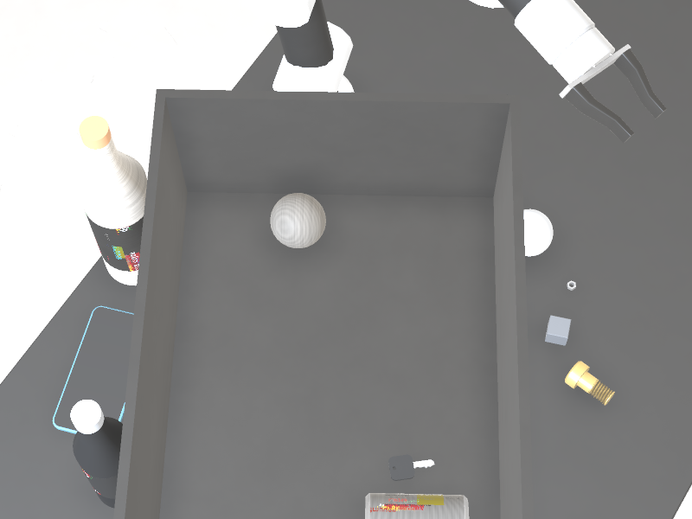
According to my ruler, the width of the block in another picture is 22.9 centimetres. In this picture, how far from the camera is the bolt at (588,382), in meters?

1.6

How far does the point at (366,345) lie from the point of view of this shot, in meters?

1.65

